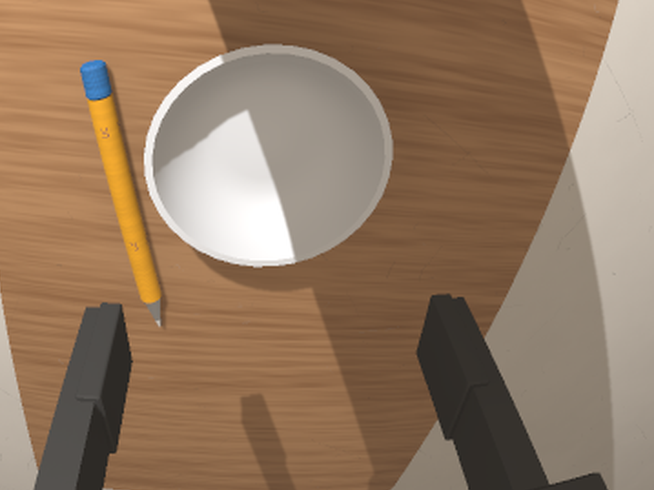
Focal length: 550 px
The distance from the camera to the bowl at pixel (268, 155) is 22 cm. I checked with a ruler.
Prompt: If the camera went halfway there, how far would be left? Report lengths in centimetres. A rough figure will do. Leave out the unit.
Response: 11

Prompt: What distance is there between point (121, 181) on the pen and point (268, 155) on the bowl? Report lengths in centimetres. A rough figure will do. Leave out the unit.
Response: 6

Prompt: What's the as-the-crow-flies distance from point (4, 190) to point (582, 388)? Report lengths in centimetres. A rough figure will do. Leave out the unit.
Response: 40

